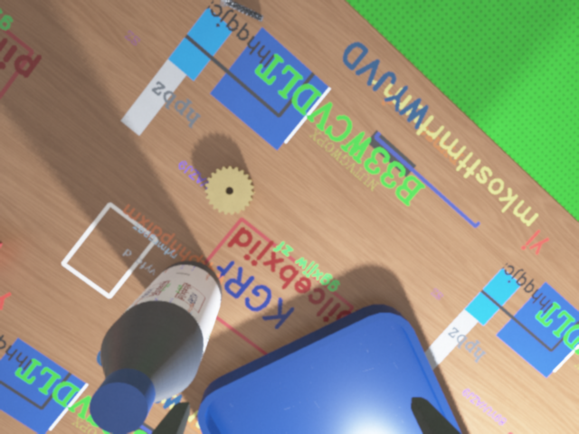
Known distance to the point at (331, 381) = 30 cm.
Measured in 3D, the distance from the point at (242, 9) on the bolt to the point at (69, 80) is 12.9 cm.
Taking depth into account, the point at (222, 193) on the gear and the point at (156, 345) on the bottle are 11.9 cm apart.
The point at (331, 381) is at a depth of 30 cm.
